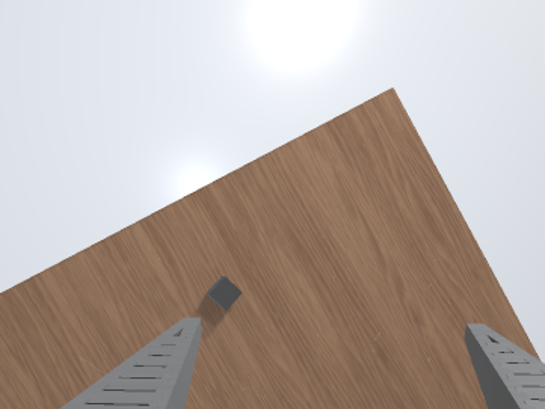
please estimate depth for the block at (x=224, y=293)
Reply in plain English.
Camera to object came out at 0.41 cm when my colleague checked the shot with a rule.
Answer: I think there's been a mix-up: it looks like 0.407 metres, not 0.41 cm.
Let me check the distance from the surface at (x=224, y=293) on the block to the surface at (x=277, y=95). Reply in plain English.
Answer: My estimate is 0.818 metres.
